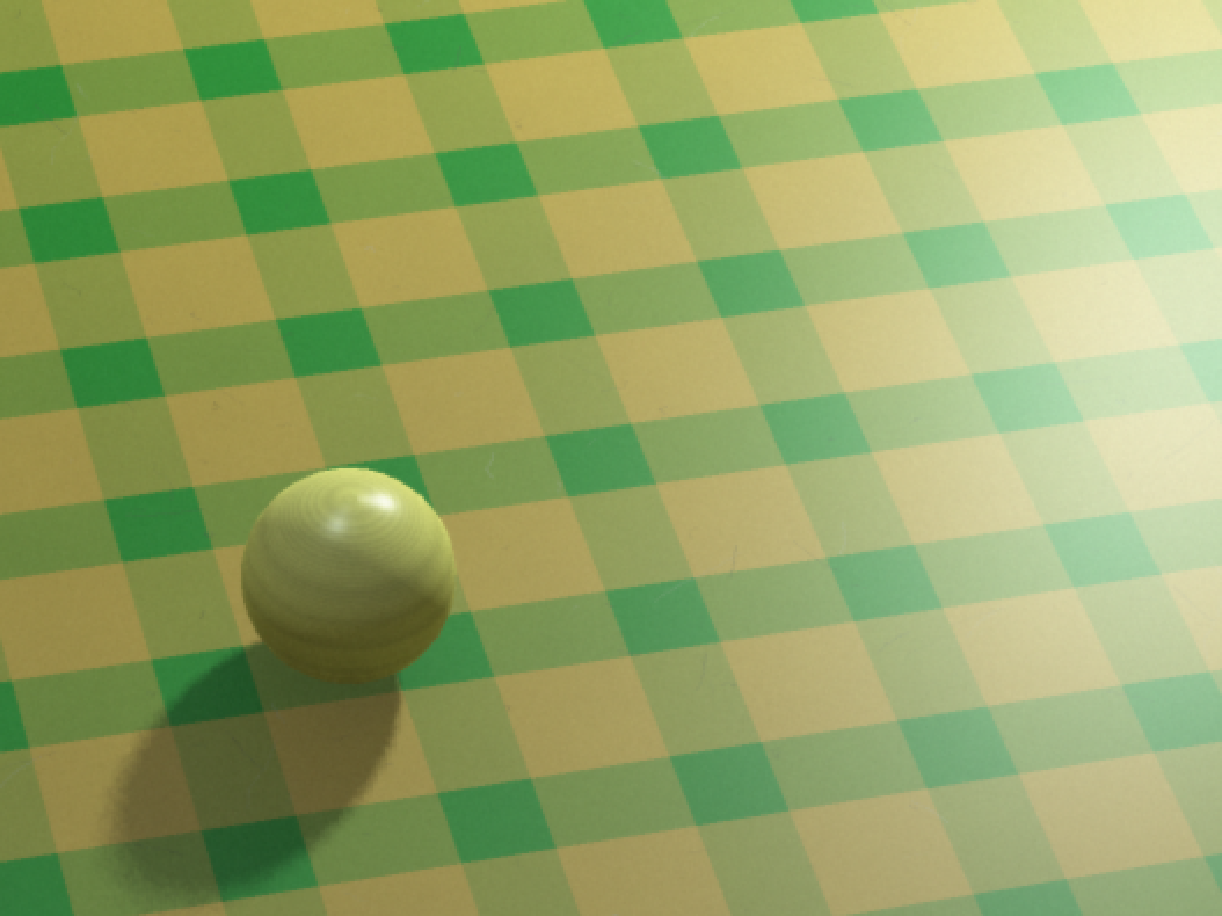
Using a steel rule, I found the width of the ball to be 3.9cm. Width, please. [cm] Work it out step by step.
True size = 3.9 cm (as stated)
So the width is 3.9 cm.
